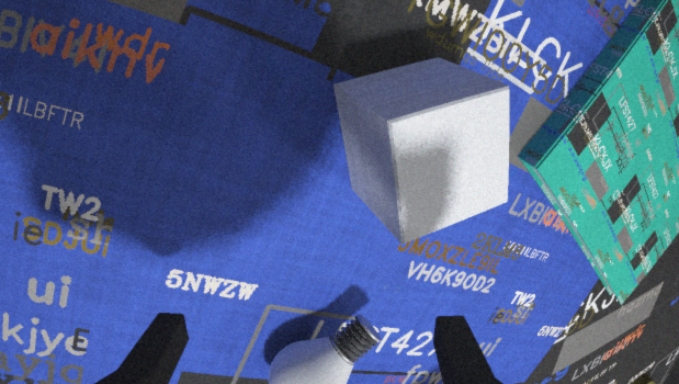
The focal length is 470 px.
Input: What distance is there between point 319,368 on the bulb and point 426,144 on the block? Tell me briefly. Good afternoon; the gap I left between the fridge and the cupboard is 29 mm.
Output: roughly 90 mm
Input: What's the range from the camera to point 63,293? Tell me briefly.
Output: Somewhere near 131 mm.
